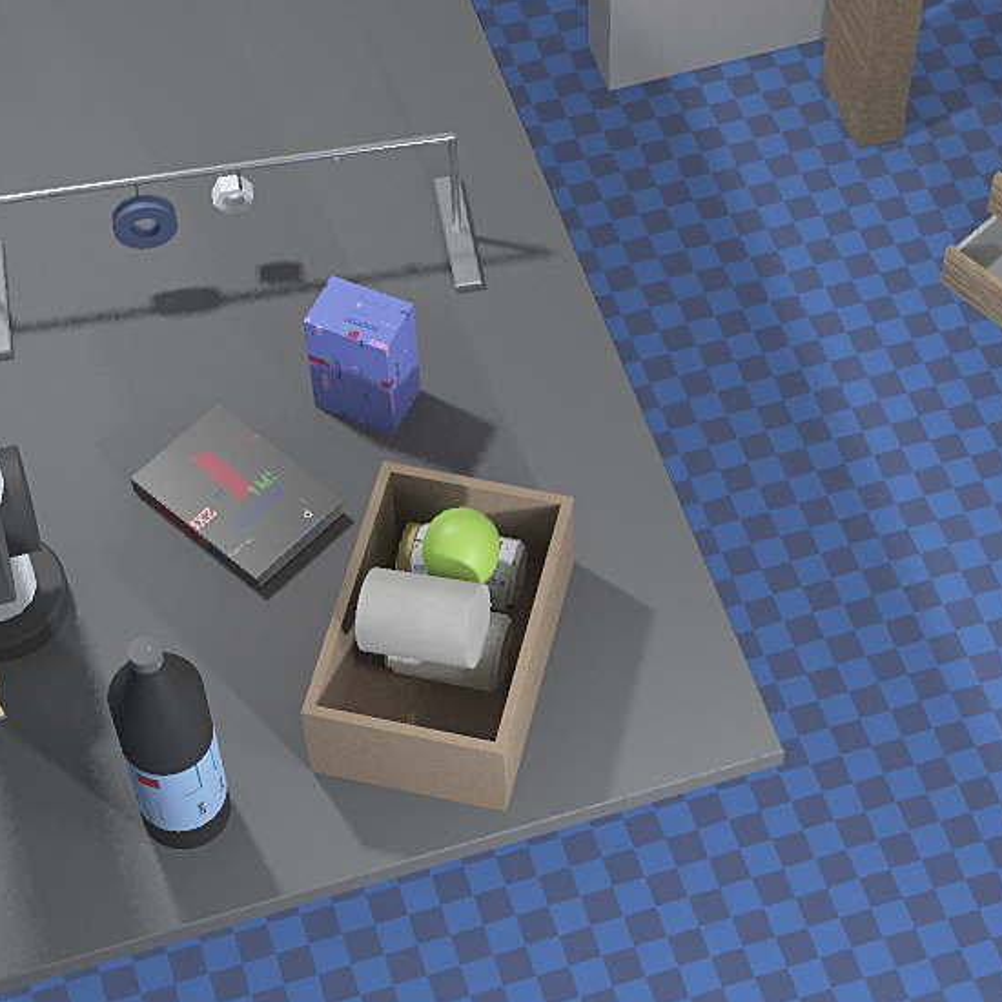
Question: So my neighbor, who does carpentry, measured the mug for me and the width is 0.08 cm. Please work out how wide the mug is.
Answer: Roughly 0.08 meters. The 0.08 cm figure must have the wrong number or unit.

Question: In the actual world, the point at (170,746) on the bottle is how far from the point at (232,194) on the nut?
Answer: Close to 0.73 meters.

